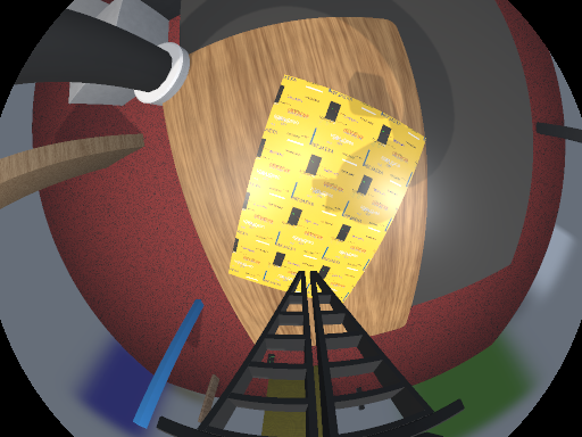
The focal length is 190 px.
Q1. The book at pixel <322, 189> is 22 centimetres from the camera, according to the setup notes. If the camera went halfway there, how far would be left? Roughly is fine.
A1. Going by the figure you gave, it's 11 centimetres.

